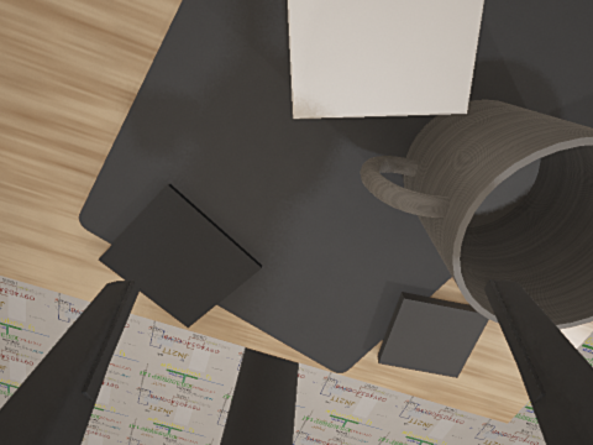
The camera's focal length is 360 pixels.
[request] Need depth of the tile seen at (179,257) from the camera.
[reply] Approx. 286 mm.
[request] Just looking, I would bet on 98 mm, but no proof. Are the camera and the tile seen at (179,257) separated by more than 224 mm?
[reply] Yes.
